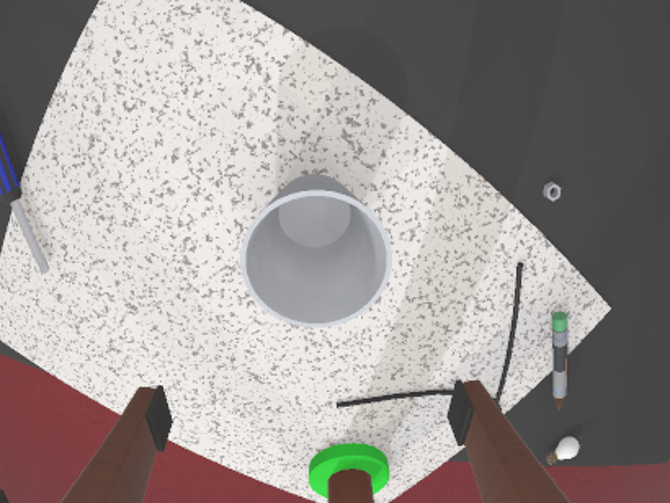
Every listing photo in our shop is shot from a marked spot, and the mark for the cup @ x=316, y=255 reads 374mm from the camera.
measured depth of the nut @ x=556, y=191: 379mm
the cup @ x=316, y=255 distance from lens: 374mm
